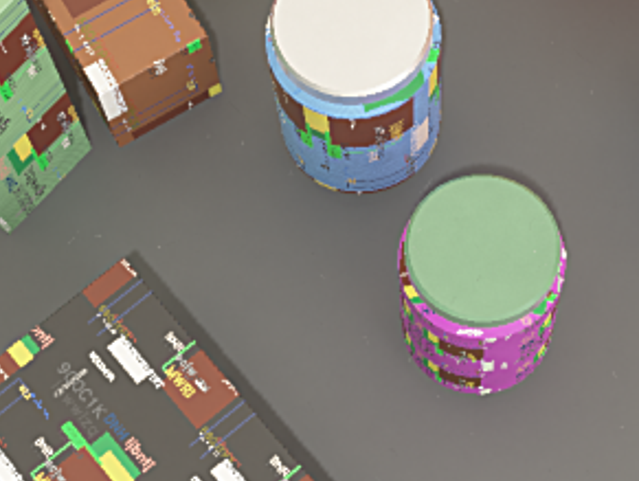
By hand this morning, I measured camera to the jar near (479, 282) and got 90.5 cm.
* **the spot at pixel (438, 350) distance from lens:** 95.9 cm
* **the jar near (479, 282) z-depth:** 90.5 cm
